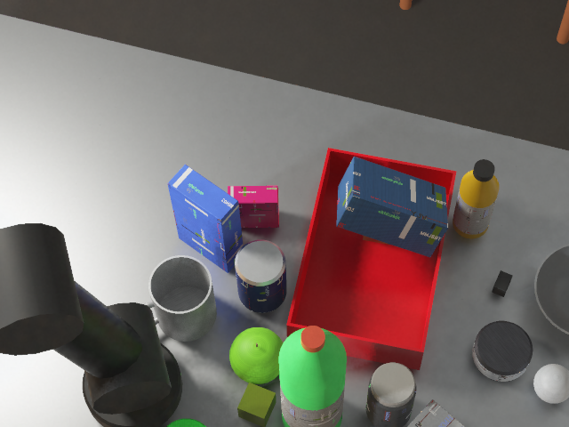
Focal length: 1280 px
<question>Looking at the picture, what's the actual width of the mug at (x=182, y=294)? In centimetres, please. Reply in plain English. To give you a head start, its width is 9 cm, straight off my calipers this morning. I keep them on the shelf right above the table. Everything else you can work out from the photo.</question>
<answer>According to the information above, 9 cm.</answer>
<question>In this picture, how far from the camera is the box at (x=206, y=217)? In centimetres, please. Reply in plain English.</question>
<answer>The depth is 165 cm.</answer>
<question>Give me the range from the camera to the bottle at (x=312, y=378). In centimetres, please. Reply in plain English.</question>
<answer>It's 146 cm away.</answer>
